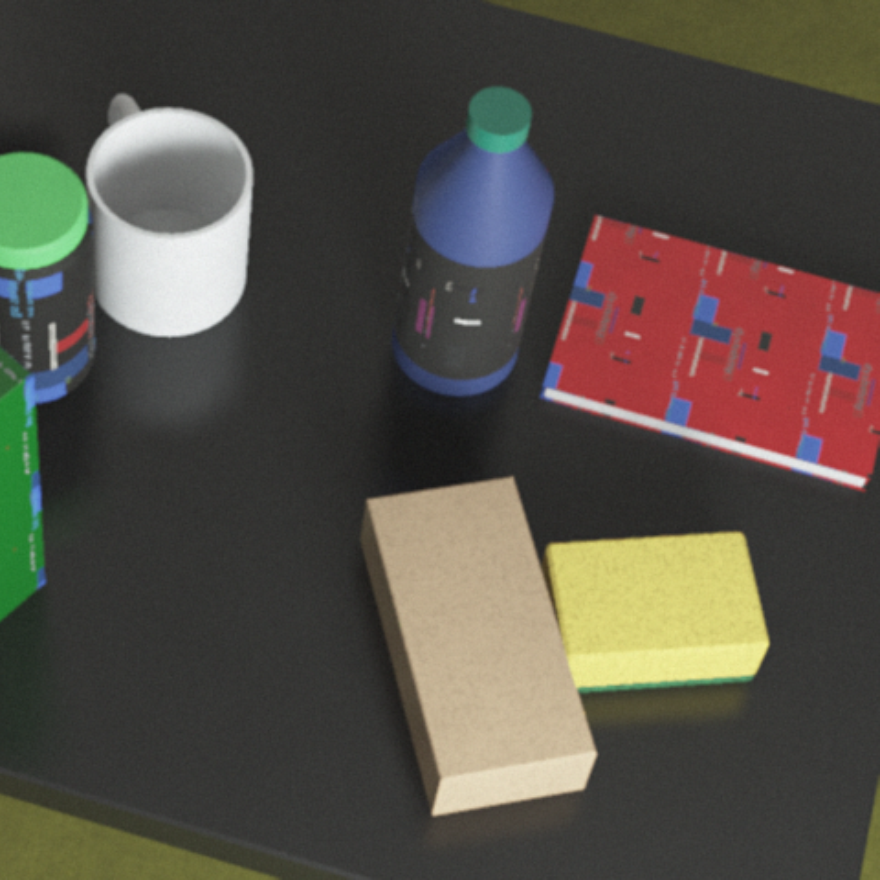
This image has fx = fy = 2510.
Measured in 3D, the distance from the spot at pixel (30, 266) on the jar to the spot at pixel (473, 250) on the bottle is 0.22 m.
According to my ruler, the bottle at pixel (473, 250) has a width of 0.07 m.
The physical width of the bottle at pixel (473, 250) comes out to 0.07 m.
